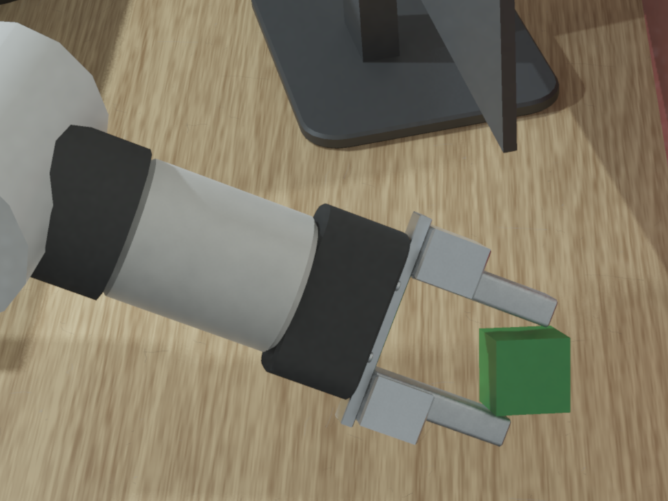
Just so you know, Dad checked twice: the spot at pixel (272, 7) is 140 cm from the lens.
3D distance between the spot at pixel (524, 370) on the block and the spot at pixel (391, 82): 44 cm.
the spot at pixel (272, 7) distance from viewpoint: 140 cm.
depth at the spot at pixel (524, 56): 133 cm.
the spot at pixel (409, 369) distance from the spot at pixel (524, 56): 31 cm.
